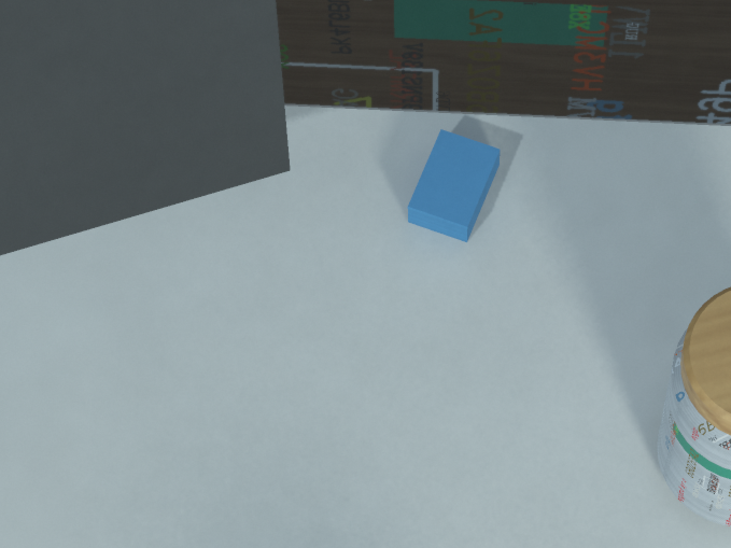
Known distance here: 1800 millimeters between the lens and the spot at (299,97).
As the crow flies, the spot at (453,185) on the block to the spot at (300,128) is 68 millimeters.
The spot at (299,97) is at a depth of 1800 millimeters.
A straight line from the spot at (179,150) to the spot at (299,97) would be 795 millimeters long.
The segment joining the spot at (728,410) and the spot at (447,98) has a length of 810 millimeters.
